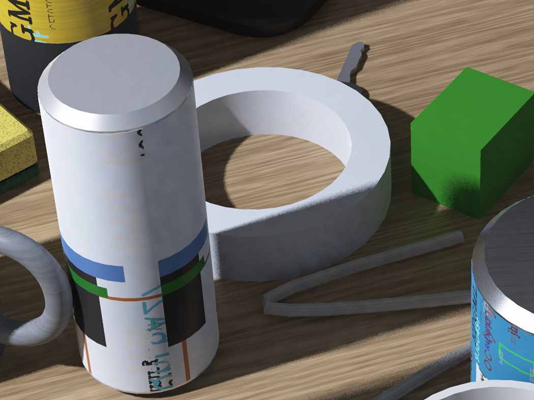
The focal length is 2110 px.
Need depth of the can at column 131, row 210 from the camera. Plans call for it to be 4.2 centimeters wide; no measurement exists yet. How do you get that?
Physical span ~ 5.2 cm
Edge pixels: (59, 224), (205, 203)
Span in the image = sqrt((205 - 59)**2 + (224 - 203)**2) = 148 px
Distance = focal length * physical span / span in the image = 2110 * 5.2 / 148 = 74.1 cm
